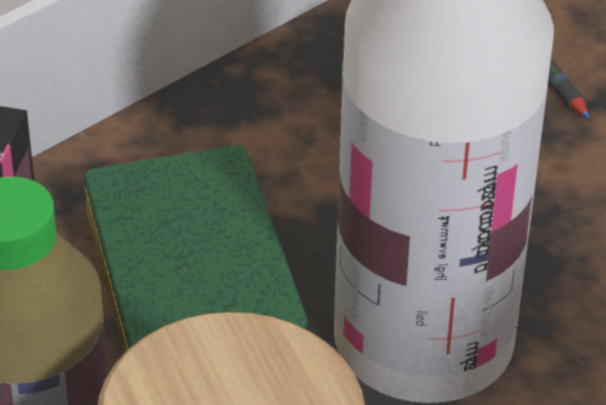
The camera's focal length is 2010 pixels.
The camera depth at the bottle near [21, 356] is 65.3 centimeters.
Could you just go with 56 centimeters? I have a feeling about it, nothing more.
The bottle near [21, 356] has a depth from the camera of 65.3 centimeters.
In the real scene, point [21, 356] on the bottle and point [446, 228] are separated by 15.4 centimeters, point to point.
